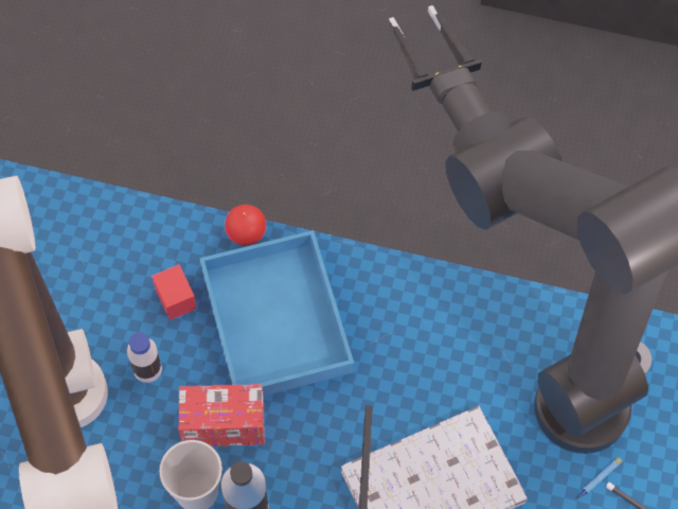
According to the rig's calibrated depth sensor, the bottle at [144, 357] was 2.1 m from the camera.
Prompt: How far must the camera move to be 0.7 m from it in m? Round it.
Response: 1.4 m

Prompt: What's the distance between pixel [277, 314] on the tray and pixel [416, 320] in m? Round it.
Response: 0.2 m

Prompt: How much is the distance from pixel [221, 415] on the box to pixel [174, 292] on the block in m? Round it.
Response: 0.2 m

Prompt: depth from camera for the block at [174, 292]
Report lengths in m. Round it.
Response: 2.2 m

